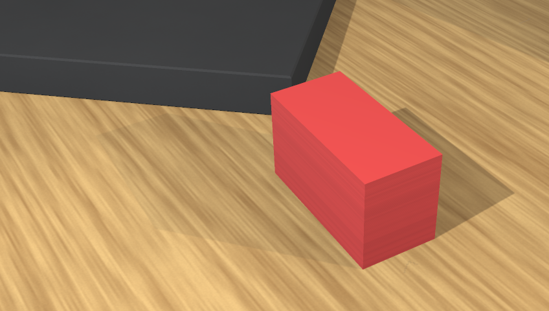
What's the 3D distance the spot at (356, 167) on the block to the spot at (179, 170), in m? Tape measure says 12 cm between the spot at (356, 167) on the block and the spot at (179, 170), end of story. It comes to 0.12 meters.
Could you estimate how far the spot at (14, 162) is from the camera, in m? Depth: 0.444 meters.
